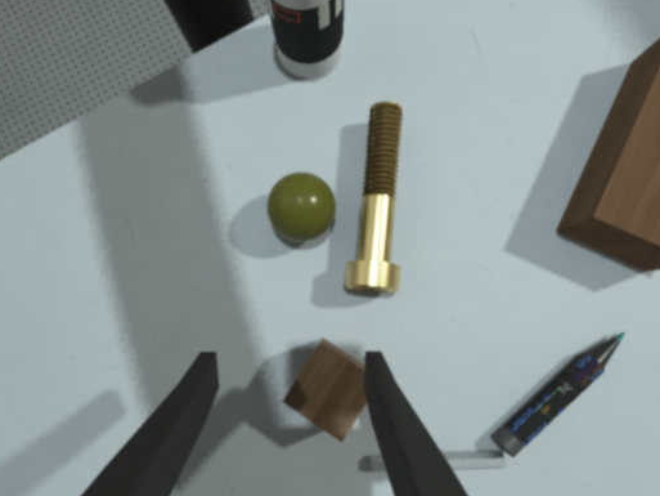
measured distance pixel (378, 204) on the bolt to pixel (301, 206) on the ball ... 4 centimeters
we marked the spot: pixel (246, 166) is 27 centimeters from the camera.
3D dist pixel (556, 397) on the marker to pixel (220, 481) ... 20 centimeters
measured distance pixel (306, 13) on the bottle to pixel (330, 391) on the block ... 19 centimeters
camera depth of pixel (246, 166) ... 27 centimeters
